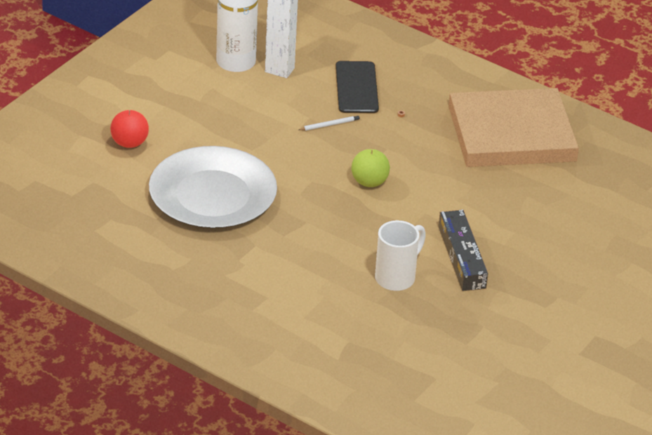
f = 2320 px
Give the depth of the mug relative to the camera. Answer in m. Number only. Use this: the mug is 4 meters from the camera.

4

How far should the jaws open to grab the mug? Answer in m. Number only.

0.07

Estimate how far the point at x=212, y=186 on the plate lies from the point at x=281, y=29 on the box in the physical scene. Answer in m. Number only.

0.38

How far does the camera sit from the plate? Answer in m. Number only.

4.23

